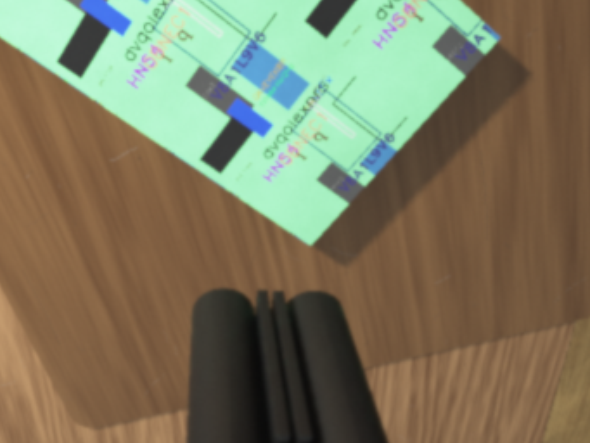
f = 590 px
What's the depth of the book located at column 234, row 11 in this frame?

roughly 0.268 meters

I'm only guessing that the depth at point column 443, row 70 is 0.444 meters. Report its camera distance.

roughly 0.295 meters

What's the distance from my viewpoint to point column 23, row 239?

roughly 0.32 meters

